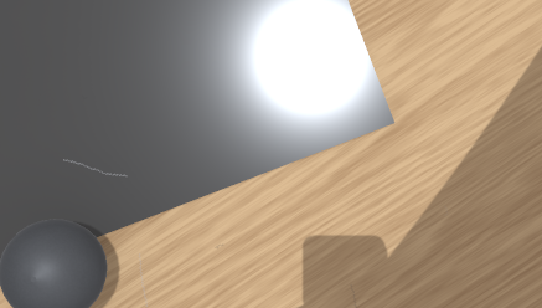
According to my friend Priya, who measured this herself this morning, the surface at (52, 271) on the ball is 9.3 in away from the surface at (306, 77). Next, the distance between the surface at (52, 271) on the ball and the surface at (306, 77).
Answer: I'll go with the given 9.3 in.
